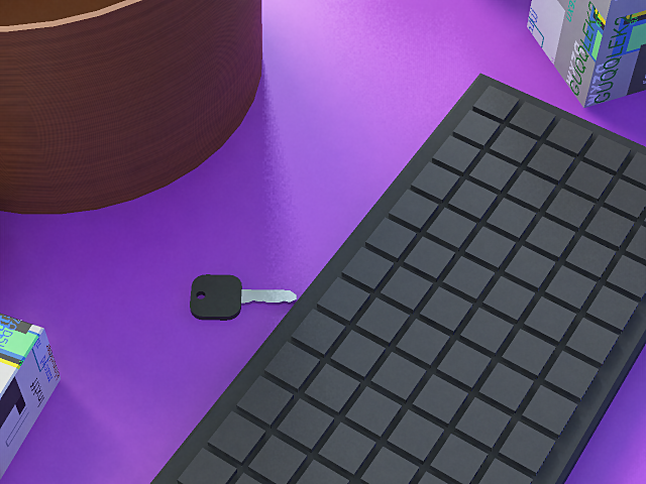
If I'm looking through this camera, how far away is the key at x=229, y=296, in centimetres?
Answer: 52.4
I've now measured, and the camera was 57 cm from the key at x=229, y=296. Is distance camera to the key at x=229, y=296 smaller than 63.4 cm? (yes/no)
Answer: Yes.
